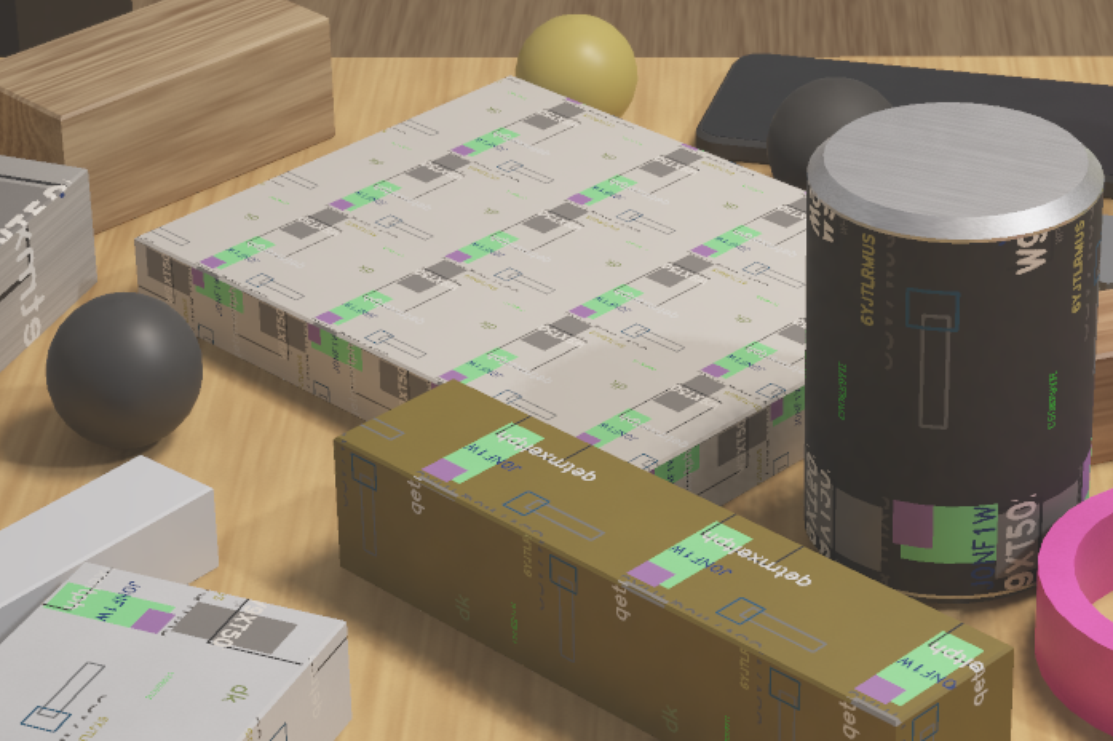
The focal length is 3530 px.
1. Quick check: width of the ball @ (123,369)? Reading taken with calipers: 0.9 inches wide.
It's 0.9 inches, as stated.
